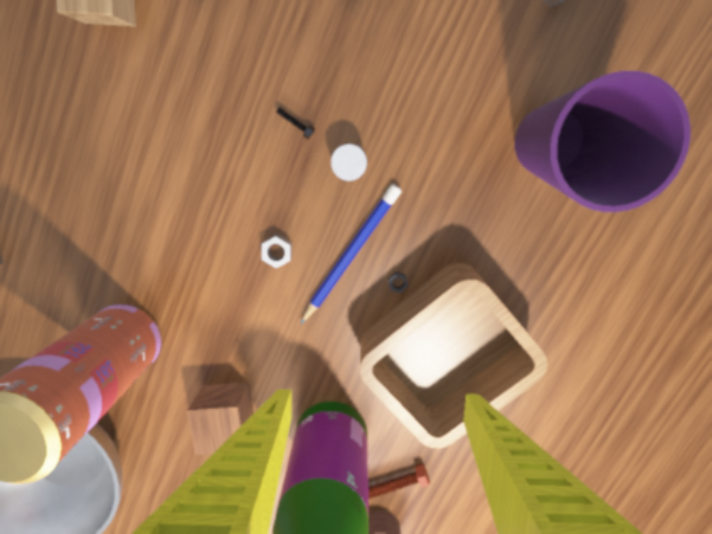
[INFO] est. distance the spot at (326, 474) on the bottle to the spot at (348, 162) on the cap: 194 millimetres
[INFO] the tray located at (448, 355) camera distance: 368 millimetres
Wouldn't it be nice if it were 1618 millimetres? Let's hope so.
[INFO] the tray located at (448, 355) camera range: 368 millimetres
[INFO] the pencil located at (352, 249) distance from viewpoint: 344 millimetres
